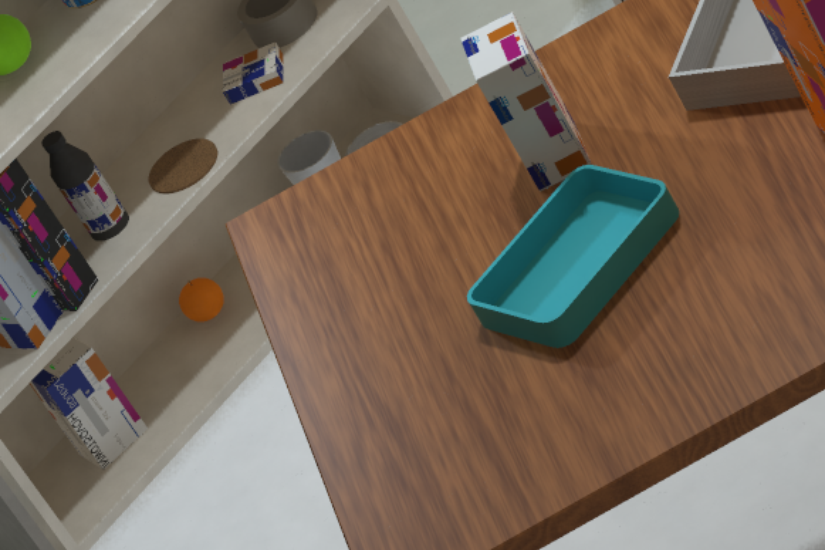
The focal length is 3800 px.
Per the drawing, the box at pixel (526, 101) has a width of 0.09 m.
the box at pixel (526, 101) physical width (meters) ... 0.09
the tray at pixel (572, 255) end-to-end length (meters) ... 0.3
